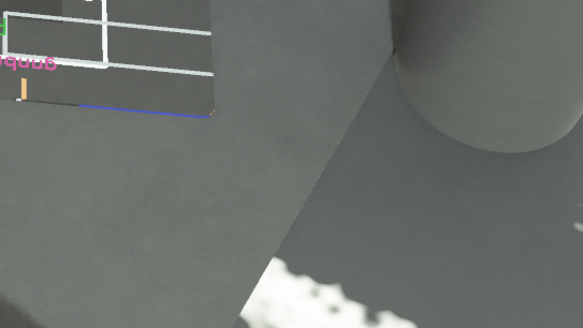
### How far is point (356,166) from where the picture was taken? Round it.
Point (356,166) has a depth from the camera of 63 cm.

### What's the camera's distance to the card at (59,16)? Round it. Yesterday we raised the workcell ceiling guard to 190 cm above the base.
The camera is separated from the card at (59,16) by 63 cm.

